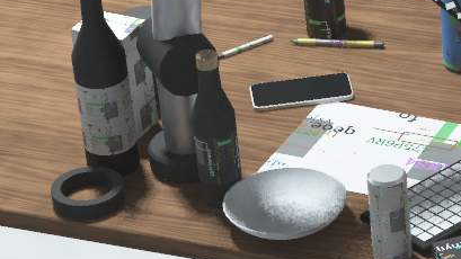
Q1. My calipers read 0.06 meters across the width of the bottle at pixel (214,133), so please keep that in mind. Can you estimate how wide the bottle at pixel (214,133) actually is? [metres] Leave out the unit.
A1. 0.06

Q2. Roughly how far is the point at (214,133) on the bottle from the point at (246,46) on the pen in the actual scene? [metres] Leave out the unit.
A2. 0.47

